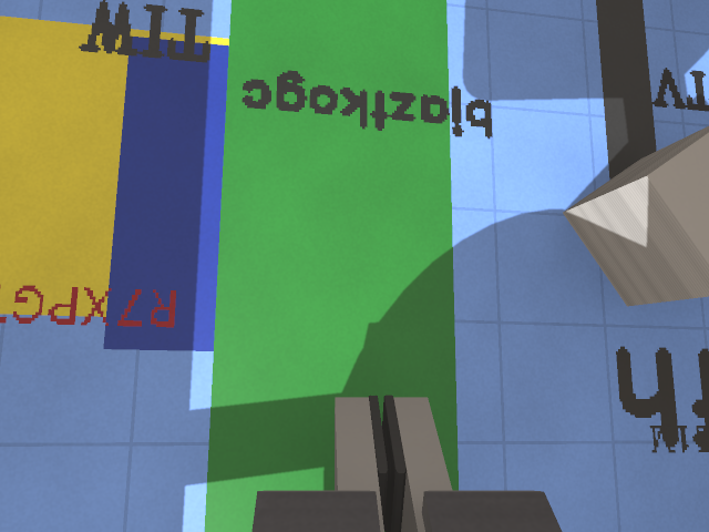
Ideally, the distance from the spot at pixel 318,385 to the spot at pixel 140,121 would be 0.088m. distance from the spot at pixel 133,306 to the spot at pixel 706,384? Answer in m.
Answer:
0.132
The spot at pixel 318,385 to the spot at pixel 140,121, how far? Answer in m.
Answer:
0.069
